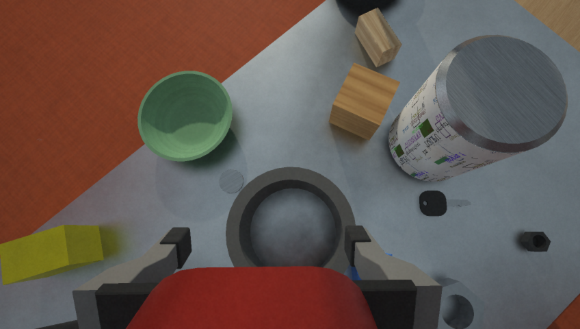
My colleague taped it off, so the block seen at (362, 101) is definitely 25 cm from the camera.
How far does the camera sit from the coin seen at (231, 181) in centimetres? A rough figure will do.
28
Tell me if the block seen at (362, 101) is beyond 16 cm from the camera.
yes
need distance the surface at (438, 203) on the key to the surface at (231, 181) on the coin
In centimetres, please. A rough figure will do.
19
